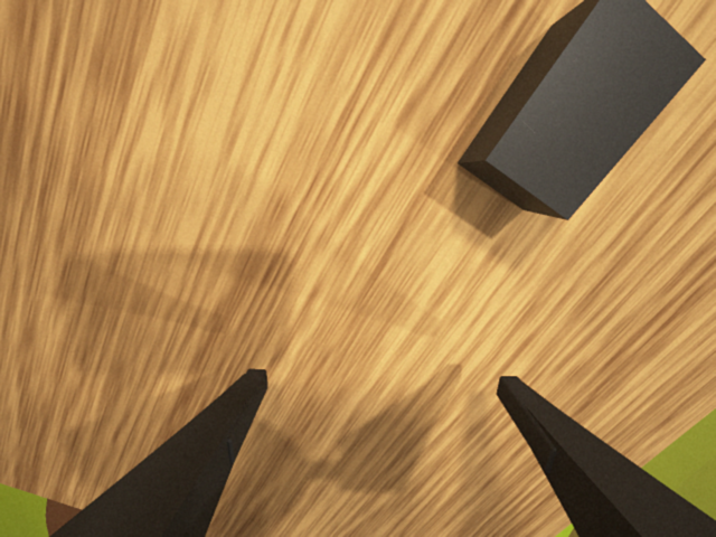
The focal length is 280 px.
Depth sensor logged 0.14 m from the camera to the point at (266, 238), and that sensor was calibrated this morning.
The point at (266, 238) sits 0.14 m from the camera.
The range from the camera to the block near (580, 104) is 0.09 m.
